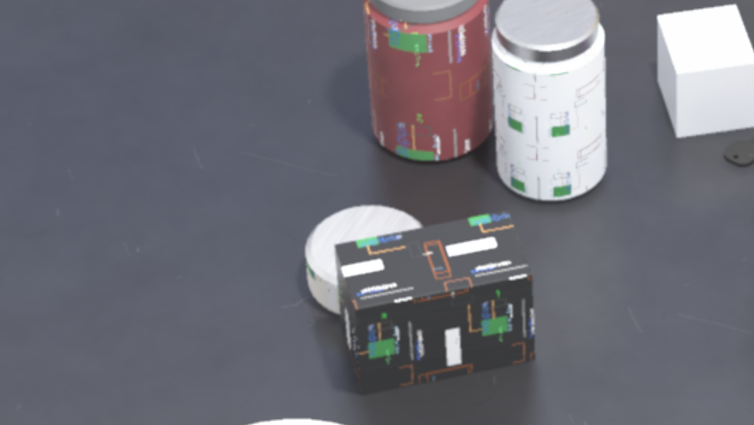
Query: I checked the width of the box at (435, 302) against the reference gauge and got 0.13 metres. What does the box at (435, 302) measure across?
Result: 0.13 metres.
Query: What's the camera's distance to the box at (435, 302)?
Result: 2.32 metres.
